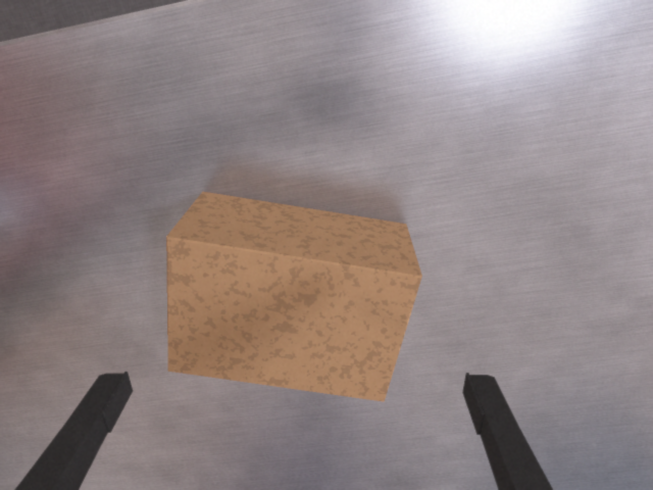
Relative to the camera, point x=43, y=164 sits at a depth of 26 cm.
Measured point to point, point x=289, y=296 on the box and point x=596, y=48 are 20 cm apart.
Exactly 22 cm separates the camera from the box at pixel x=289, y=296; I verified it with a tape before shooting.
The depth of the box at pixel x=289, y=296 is 22 cm.
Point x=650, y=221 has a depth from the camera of 26 cm.
